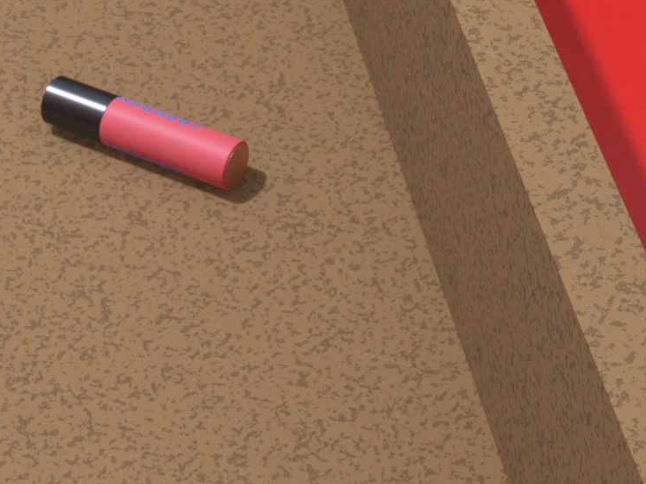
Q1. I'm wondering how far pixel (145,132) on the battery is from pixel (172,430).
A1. 0.07m

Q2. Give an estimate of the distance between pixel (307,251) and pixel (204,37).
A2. 0.069m

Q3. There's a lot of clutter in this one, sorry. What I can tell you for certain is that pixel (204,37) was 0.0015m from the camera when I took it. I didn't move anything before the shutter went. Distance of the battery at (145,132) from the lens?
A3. 0.424m

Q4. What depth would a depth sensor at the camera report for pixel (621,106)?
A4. 0.445m

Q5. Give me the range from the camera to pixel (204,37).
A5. It looks closer to 0.458m, so I'd double-check that 0.0015m.

